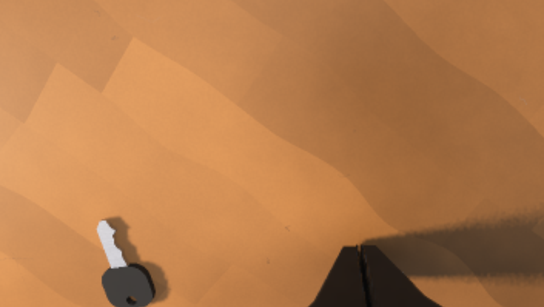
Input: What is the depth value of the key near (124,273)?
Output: ~17.5 centimeters
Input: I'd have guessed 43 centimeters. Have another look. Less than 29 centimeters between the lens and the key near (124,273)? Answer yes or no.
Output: yes
